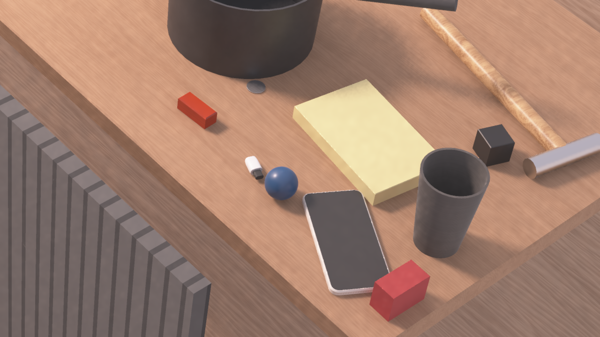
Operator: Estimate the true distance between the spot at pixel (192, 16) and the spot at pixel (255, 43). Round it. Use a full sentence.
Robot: Going straight from the spot at pixel (192, 16) to the spot at pixel (255, 43) covers 8 centimeters.
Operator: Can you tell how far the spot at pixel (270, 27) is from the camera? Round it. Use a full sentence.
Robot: Relative to the camera, the spot at pixel (270, 27) sits at a depth of 199 centimeters.
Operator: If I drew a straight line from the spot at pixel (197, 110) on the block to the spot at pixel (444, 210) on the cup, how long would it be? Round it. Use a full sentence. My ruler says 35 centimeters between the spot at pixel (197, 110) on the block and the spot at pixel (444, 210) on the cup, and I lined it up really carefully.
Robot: The distance from the spot at pixel (197, 110) on the block to the spot at pixel (444, 210) on the cup is 35 centimeters.
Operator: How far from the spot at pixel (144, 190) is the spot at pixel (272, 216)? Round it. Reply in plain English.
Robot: Straight-line distance, the spot at pixel (272, 216) to the spot at pixel (144, 190): 122 centimeters.
